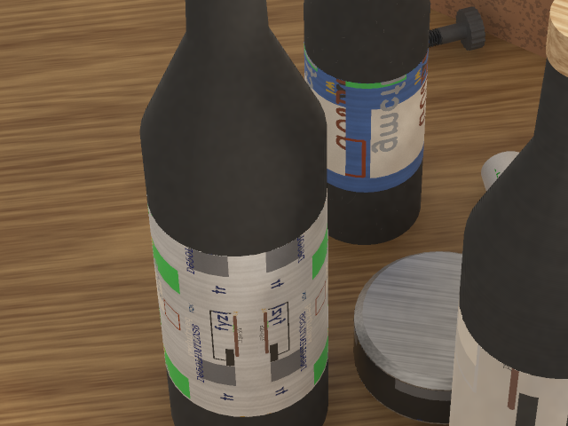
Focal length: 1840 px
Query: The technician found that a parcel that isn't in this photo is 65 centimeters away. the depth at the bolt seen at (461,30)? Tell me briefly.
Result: Estimated at 103.5 centimeters.
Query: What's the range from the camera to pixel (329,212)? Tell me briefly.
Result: Close to 94 centimeters.
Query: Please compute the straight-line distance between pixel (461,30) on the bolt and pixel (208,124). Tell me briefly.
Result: About 35.8 centimeters, straight-line.
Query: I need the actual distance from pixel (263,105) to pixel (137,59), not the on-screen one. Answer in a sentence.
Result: It's about 35.1 centimeters.
